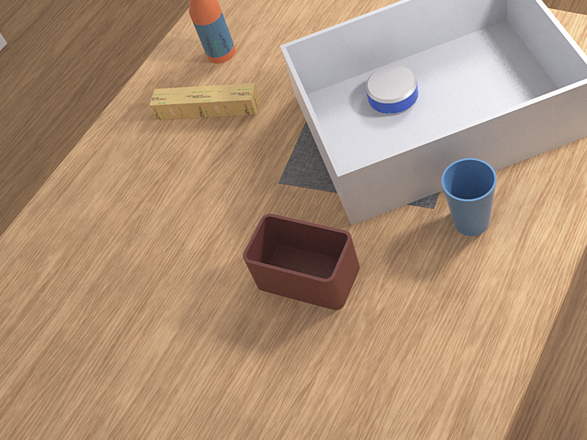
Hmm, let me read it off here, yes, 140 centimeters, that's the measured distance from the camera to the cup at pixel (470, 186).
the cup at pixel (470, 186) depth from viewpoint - 140 centimeters
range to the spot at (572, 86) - 136.5 centimeters
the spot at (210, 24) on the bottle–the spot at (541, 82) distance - 70.1 centimeters
